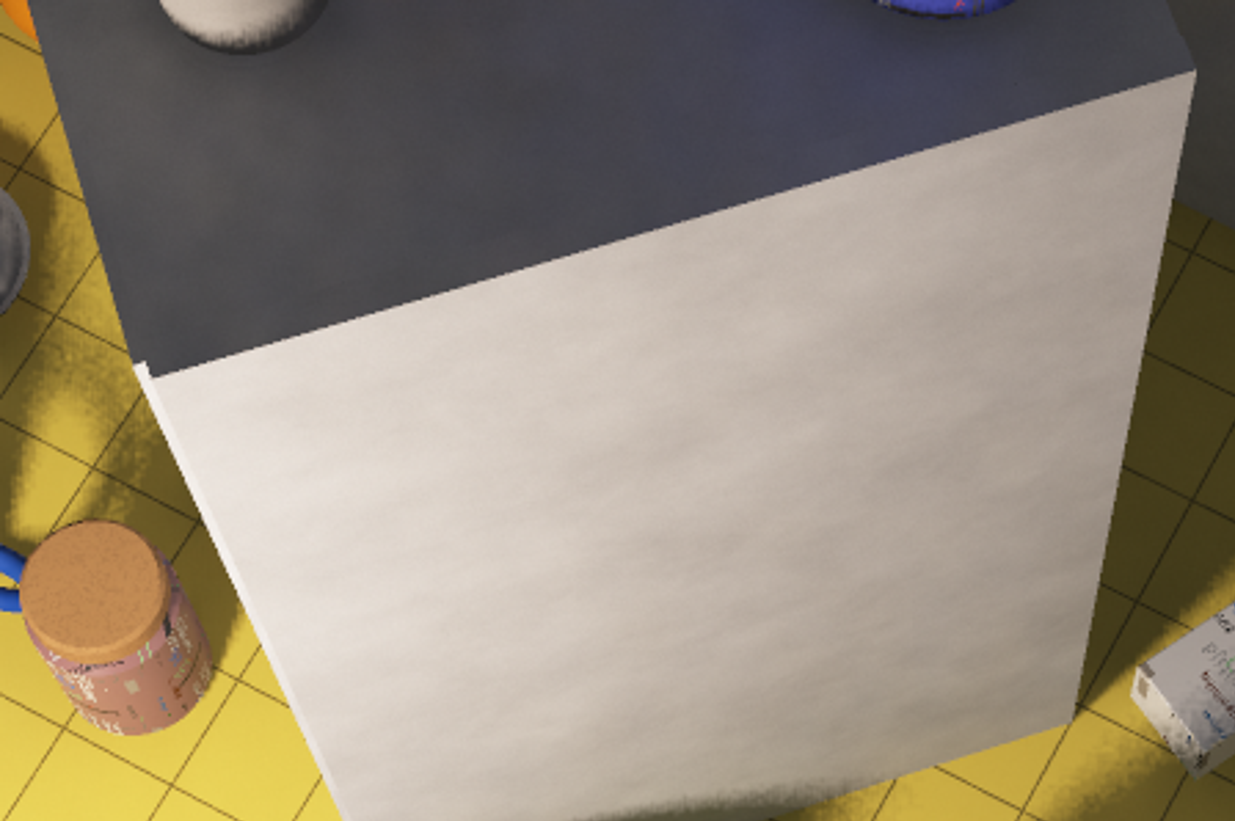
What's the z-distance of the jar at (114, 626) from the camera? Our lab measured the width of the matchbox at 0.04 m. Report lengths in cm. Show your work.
True size ≈ 5.9 cm
Opposite edges: (45, 661), (183, 592)
Size in the image = sqrt((183 - 45)^2 + (661 - 592)^2) = 154 px
Focal length ≈ 3530 px
Distance from the camera = focal length * true size / size in the image = 3530 * 5.9 / 154 = 135.2 cm
